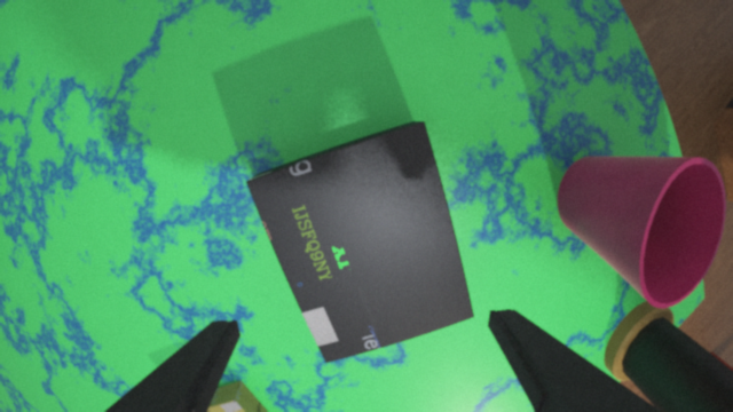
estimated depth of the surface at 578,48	20.6 cm
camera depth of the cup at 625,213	14.9 cm
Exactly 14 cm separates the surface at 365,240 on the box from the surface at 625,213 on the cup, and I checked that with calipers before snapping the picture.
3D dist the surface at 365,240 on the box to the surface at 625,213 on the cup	14 cm
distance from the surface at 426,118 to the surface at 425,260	8.5 cm
